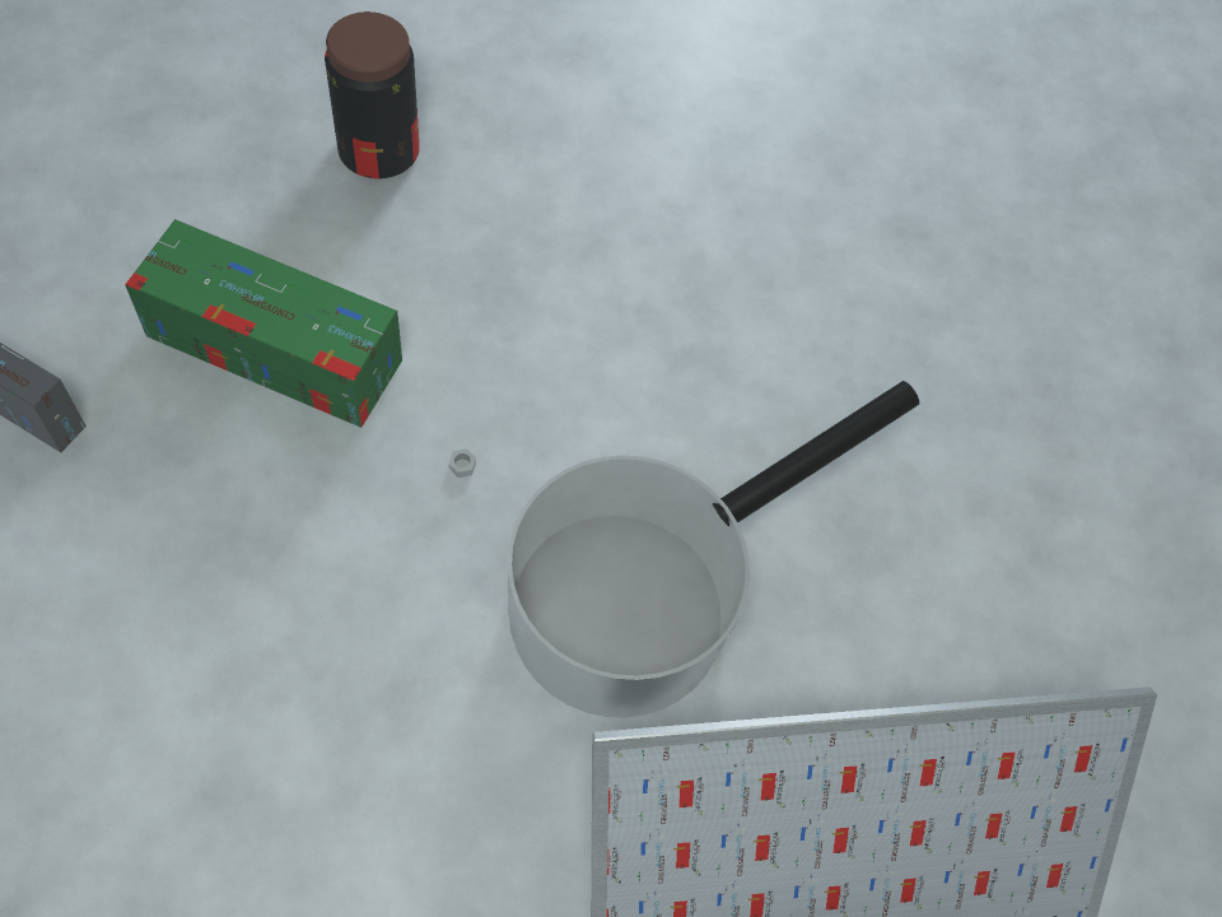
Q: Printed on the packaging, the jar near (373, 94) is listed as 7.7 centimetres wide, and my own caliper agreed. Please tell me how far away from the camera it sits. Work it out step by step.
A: True size = 7.7 cm (from the question)
Edge pixels: (331, 100), (415, 89)
Size in the image = sqrt((415 - 331)^2 + (100 - 89)^2) = 85 px
Focal length ≈ 1300 px
Depth = focal length * true size / size in the image = 1300 * 7.7 / 85 = 117.8 cm
